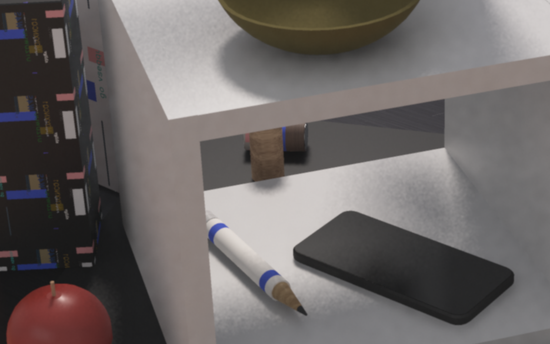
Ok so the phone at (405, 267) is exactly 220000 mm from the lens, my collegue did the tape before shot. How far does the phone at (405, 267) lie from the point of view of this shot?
It looks closer to 1084 mm, so I'd double-check that 220000 mm.
